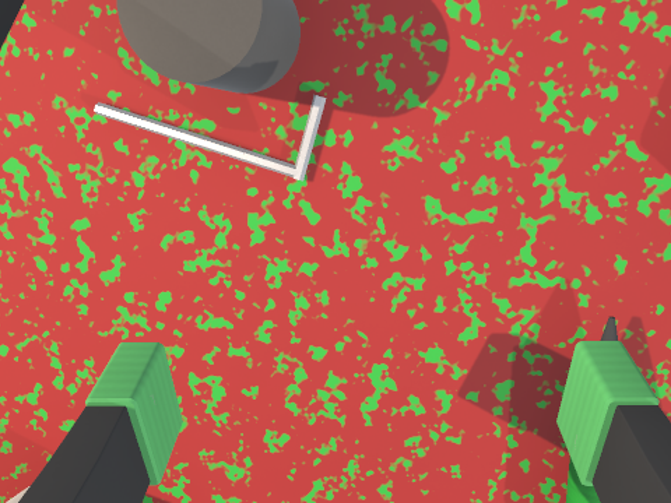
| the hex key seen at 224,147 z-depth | 0.17 m |
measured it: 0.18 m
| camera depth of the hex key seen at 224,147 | 0.18 m |
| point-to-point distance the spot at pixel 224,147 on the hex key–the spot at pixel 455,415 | 0.12 m |
